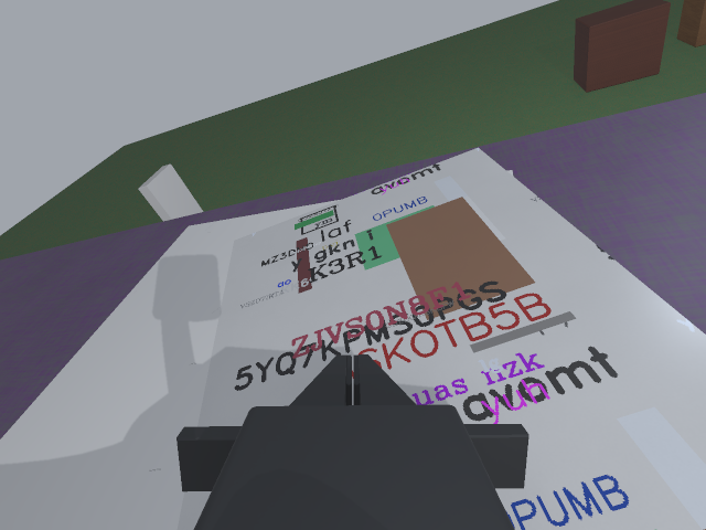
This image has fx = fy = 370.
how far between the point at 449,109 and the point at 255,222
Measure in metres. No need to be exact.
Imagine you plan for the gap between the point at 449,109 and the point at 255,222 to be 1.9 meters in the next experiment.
2.45 meters or so.
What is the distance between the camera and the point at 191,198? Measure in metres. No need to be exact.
I'd say 2.13 meters.
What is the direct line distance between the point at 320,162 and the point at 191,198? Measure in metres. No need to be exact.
0.85 meters or so.
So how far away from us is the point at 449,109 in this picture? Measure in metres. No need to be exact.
Maybe 2.45 meters.
